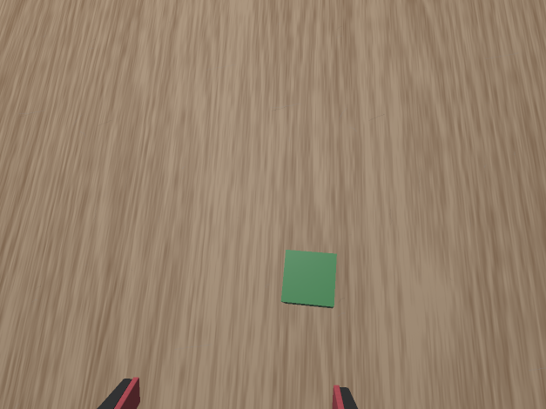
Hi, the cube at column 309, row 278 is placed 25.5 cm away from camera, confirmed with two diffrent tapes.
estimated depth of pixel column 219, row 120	34.2 cm.
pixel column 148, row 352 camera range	28.8 cm.
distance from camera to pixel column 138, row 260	31.1 cm.
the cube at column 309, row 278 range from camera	25.5 cm.
